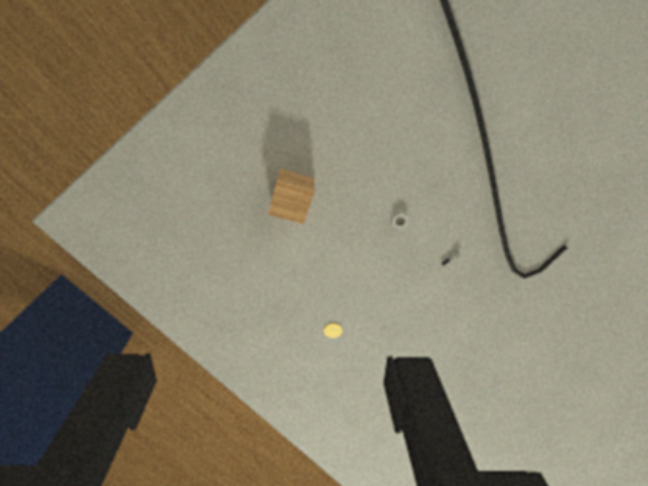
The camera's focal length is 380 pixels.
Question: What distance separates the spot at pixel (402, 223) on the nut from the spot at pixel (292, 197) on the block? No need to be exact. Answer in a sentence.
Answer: The vector from the spot at pixel (402, 223) on the nut to the spot at pixel (292, 197) on the block has a length of 13 centimetres.

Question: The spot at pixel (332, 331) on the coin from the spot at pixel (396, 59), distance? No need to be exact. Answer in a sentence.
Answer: Between the spot at pixel (332, 331) on the coin and the spot at pixel (396, 59), the distance is 31 centimetres.

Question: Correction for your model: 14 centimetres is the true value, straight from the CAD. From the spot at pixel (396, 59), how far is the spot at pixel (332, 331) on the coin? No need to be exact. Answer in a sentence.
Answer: The straight-line distance between the spot at pixel (332, 331) on the coin and the spot at pixel (396, 59) is 14 centimetres.

